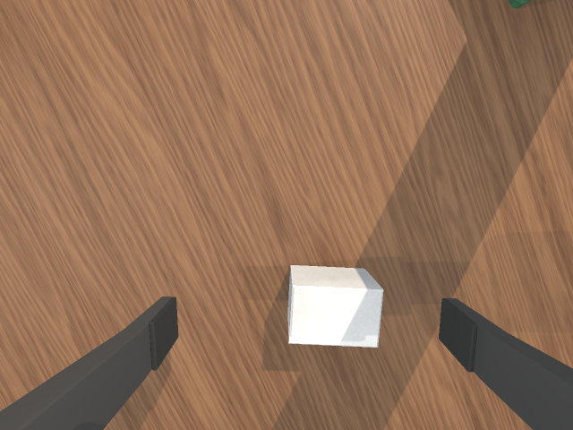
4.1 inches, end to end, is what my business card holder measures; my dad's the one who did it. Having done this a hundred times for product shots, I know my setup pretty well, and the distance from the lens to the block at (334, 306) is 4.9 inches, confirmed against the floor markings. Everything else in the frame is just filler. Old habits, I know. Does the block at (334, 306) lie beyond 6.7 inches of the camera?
nope
